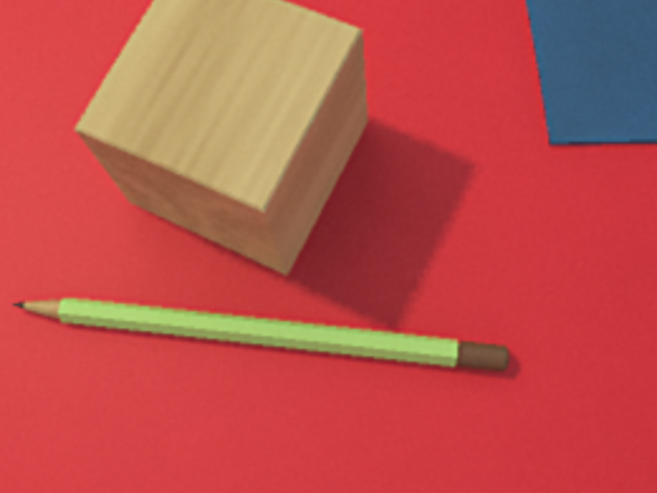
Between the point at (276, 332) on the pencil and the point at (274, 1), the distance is 90 mm.
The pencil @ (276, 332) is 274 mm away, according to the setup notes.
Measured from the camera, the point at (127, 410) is 277 mm away.
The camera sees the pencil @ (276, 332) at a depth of 274 mm.
